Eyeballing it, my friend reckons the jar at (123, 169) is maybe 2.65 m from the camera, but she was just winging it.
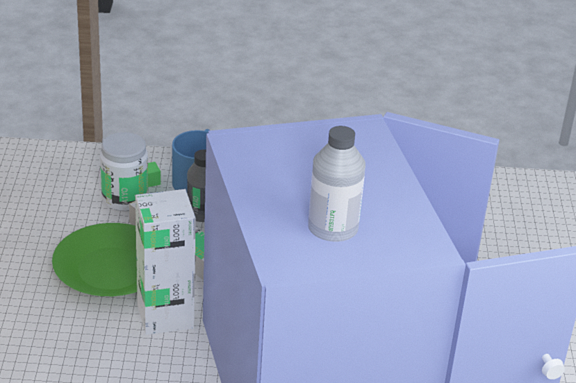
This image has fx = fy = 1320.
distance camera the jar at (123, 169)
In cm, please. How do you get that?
Physical size ~ 7.4 cm
Opposite edges: (101, 171), (147, 171)
Size in pixels = 147 - 101 = 46 px
Depth = focal length * physical size / size in pixels = 1320 * 7.4 / 46 = 212.3 cm
